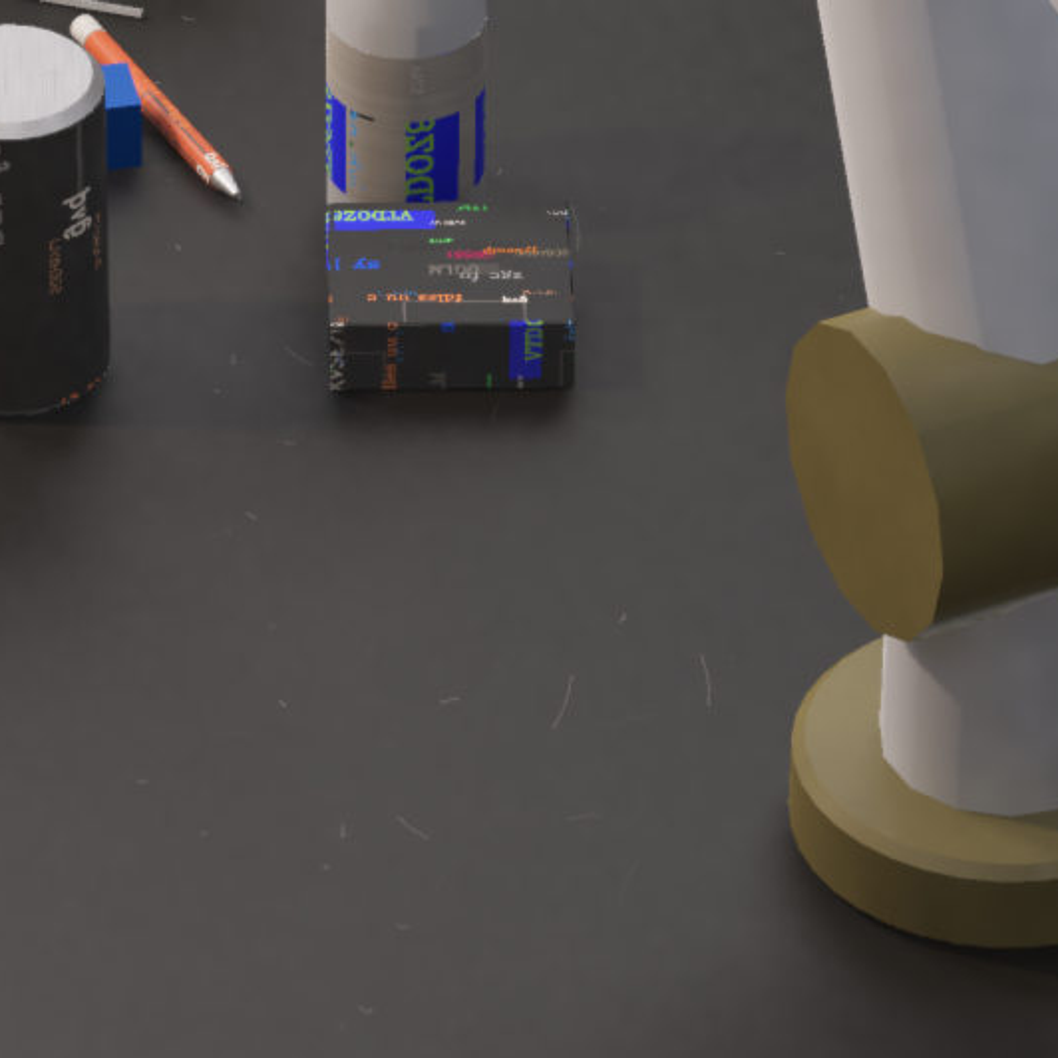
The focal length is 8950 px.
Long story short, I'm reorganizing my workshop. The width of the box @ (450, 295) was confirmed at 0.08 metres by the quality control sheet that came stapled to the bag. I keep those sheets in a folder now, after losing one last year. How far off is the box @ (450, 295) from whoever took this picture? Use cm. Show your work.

True size ≈ 8.0 cm, as given
Endpoints: (329, 297), (571, 294)
Size in the image = √((571 − 329)² + (297 − 294)²) = 242 px
Distance from the camera = focal length × true size ÷ size in the image = 8950 × 8.0 ÷ 242 = 295.9 cm
